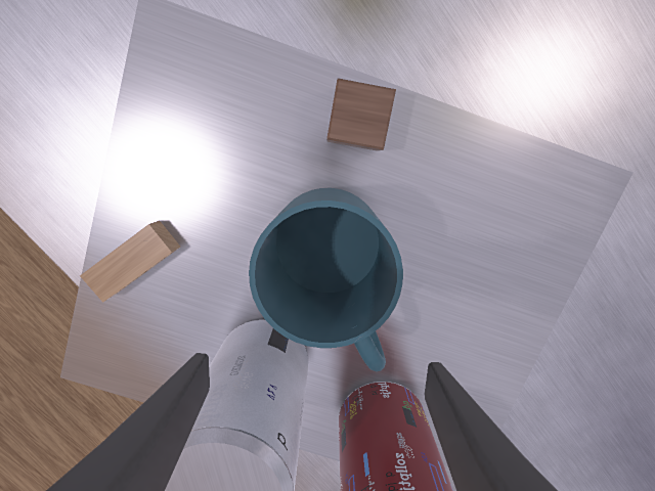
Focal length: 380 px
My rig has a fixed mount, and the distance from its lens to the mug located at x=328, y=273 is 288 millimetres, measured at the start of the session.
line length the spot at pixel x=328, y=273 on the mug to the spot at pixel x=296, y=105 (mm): 122
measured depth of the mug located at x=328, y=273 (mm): 288
